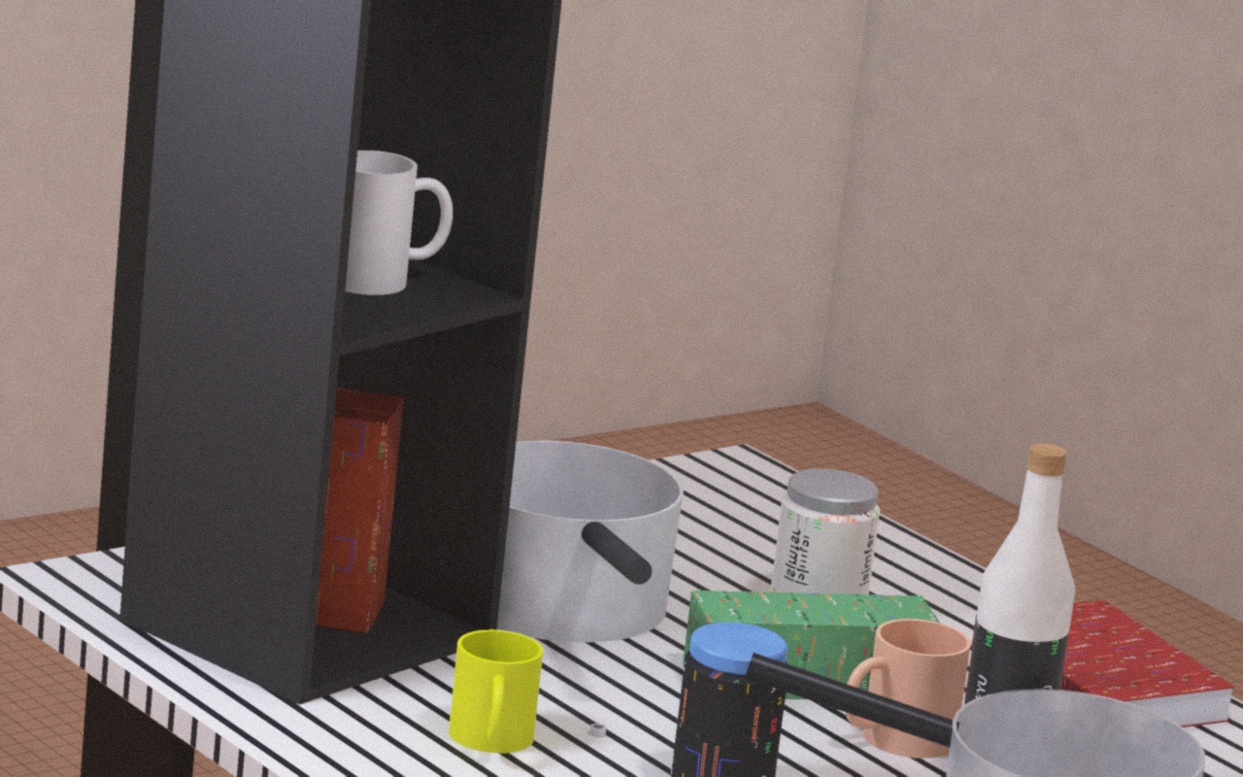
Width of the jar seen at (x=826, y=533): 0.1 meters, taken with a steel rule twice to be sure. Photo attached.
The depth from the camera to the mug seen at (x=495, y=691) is 4.04 meters.
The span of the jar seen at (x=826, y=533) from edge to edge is 0.1 meters.
